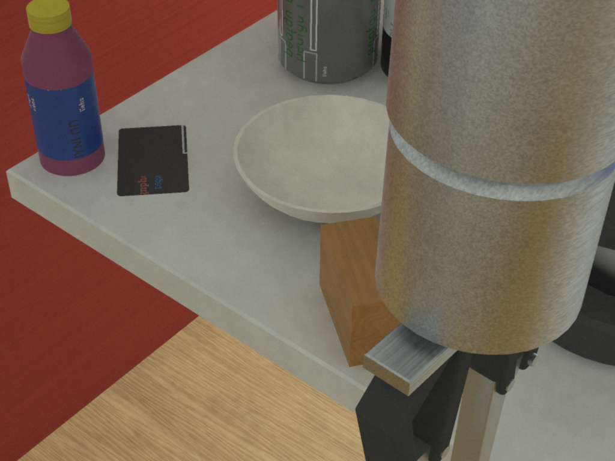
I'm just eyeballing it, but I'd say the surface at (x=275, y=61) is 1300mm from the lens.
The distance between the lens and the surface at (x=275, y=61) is 959mm.
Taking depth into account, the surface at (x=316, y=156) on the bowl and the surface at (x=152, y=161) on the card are 128mm apart.
